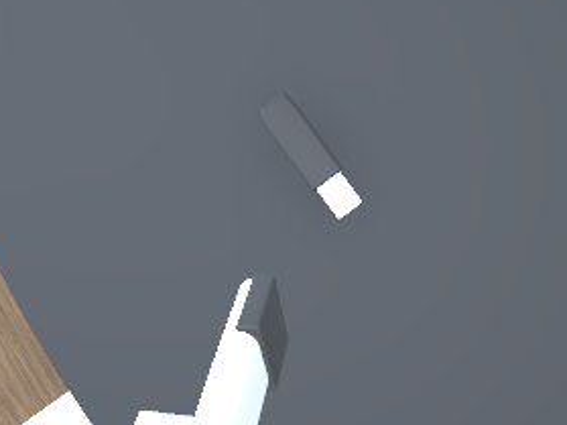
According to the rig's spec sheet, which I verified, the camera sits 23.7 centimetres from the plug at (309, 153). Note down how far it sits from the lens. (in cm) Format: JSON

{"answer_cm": 23.7}

